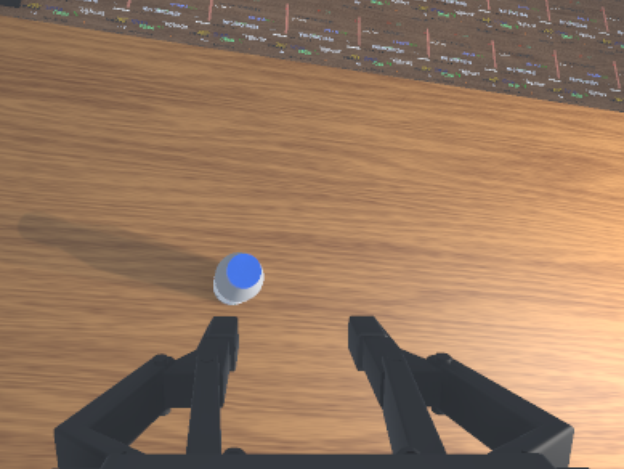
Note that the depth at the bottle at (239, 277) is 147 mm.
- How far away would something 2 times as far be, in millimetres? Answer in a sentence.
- Going by the figure you gave, it's 294 mm.
